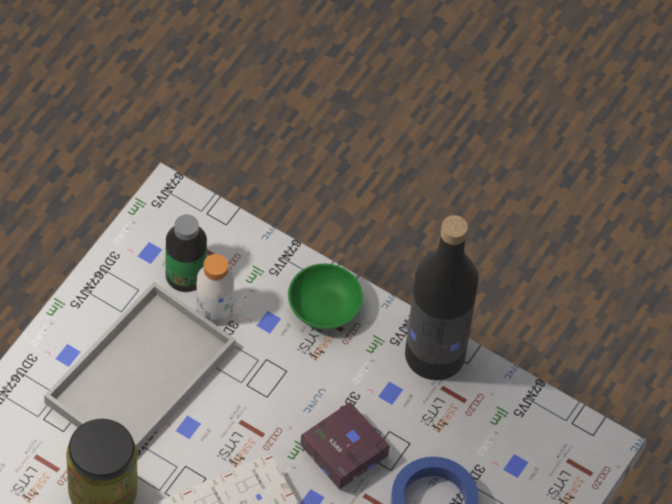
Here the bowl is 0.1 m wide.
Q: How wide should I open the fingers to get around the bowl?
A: 0.1 m
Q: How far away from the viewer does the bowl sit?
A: 4.2 m
